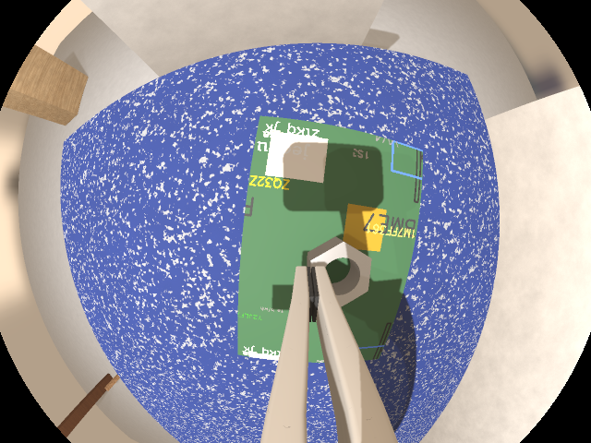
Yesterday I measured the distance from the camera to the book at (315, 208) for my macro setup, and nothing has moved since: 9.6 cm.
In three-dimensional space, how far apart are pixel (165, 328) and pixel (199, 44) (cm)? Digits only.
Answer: 44.8
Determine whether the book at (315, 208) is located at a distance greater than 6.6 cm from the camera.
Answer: Yes.
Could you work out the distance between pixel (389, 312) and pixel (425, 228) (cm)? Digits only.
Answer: 6
